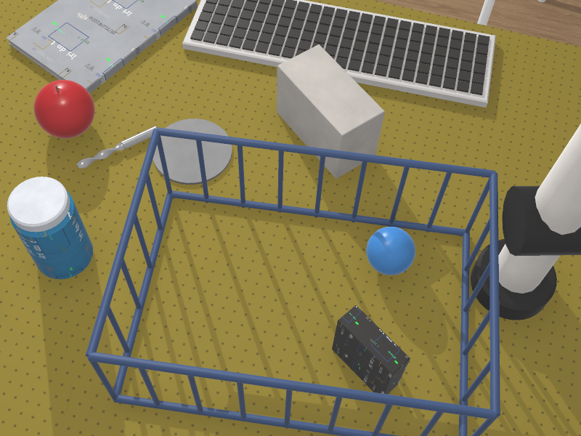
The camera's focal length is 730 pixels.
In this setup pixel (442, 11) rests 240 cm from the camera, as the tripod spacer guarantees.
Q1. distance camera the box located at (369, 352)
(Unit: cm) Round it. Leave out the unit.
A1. 72

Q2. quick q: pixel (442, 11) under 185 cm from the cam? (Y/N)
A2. N.

